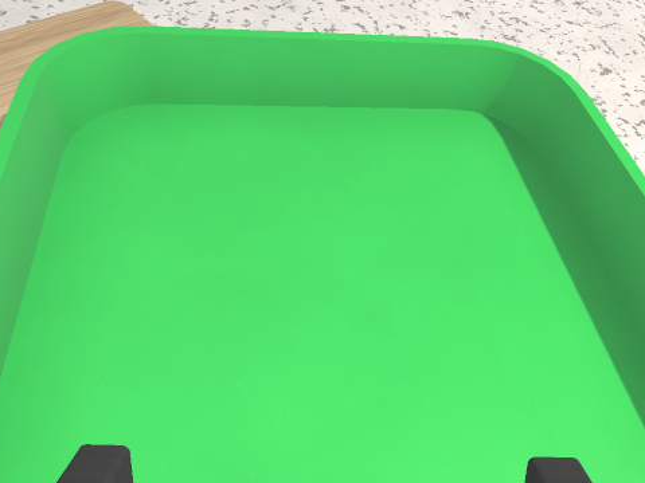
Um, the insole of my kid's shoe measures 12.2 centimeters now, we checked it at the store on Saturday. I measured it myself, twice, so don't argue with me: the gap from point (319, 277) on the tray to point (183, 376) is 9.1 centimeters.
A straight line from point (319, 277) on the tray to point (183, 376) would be 9.1 centimeters long.
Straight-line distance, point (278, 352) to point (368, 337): 4.8 centimeters.
